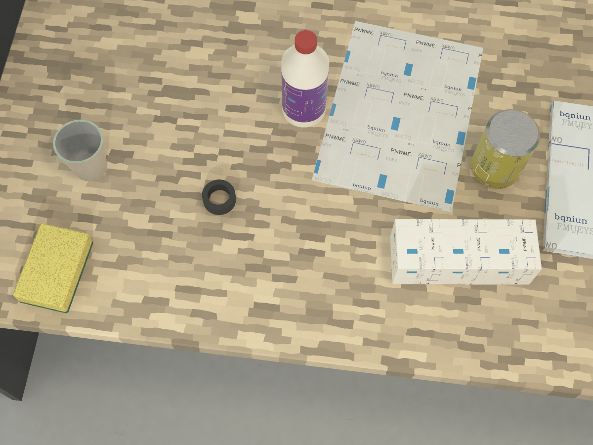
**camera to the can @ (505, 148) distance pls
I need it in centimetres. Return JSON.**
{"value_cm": 109}

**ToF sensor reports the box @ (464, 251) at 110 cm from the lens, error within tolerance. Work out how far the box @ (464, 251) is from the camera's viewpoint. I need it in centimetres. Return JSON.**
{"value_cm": 110}

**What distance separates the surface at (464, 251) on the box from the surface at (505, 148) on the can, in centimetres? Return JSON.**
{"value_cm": 15.4}

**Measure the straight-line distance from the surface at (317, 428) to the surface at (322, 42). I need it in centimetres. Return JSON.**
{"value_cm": 81.7}

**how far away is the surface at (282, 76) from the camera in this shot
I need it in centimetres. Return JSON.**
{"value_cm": 116.1}

